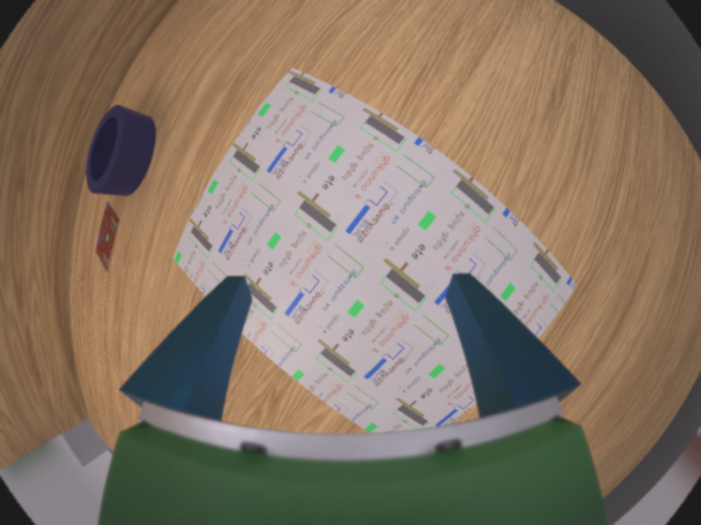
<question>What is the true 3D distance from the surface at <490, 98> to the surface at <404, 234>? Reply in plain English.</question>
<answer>Around 12.9cm, point to point.</answer>
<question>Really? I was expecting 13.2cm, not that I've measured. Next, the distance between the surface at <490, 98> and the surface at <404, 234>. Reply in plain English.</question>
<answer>Roughly 12.9cm.</answer>
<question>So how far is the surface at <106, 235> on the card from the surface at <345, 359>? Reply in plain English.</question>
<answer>About 35.4cm, straight-line.</answer>
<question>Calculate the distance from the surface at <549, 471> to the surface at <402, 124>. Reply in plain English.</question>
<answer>Around 19.3cm, point to point.</answer>
